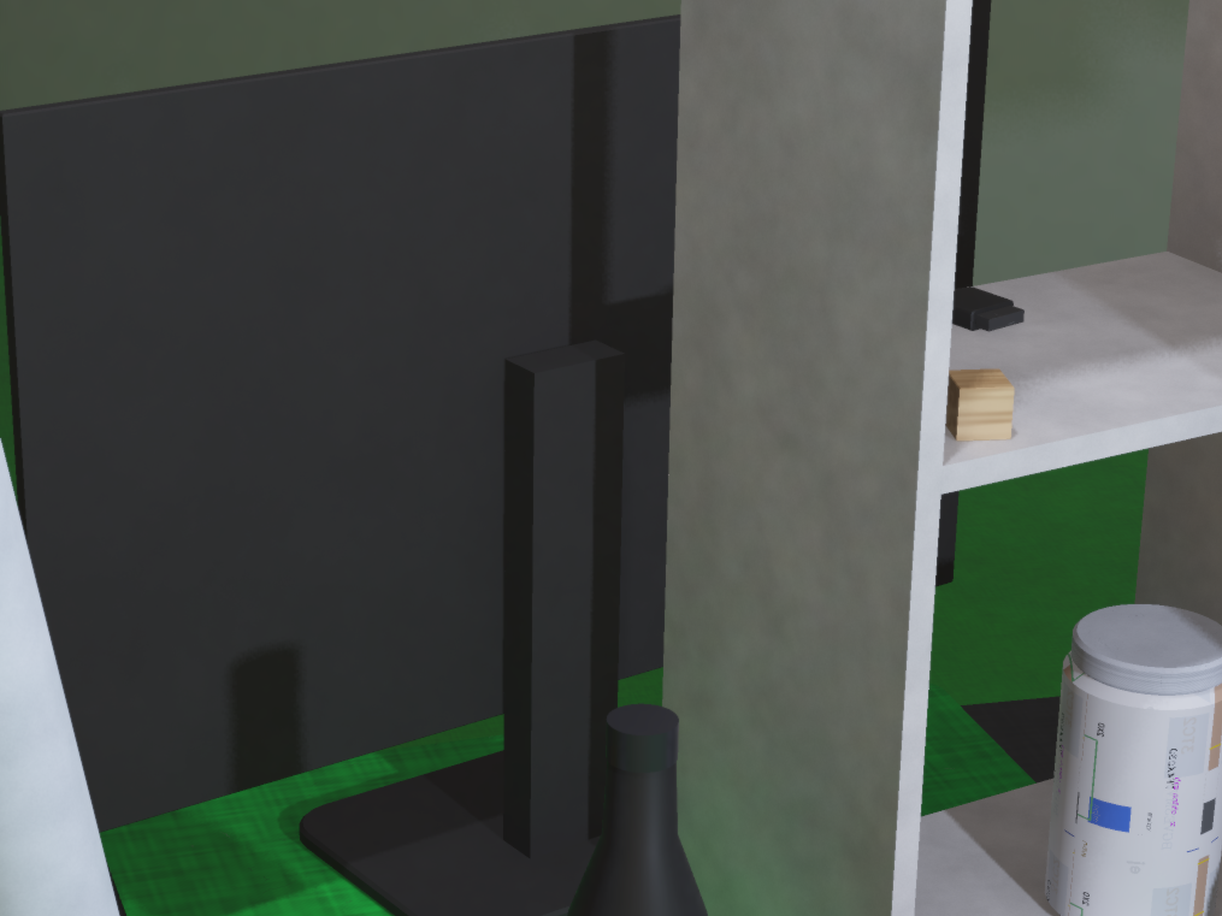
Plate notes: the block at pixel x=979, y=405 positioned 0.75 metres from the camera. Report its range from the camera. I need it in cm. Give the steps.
Distance from the camera = 75.0 cm, as given
So the depth is 75.0 cm.
